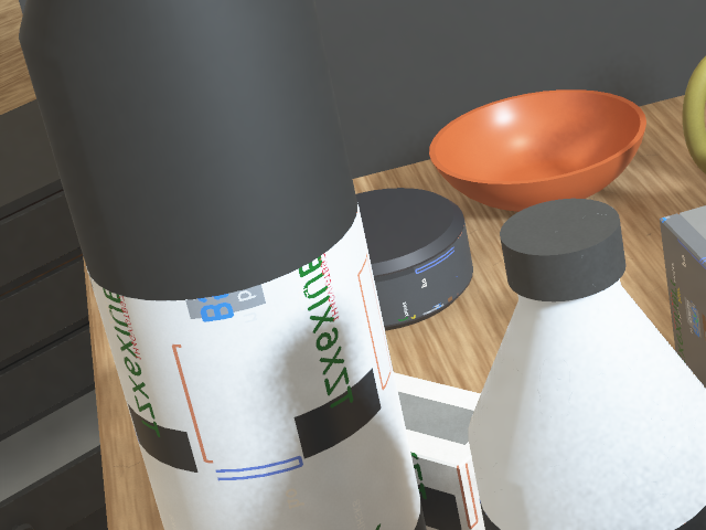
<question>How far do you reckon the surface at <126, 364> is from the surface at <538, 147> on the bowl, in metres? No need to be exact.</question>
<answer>0.42</answer>
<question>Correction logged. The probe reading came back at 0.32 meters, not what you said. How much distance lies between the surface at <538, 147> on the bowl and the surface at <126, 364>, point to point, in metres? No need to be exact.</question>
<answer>0.32</answer>
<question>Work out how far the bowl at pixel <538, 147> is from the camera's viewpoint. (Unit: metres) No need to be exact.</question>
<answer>0.7</answer>
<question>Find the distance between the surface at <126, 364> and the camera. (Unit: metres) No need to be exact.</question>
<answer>0.41</answer>
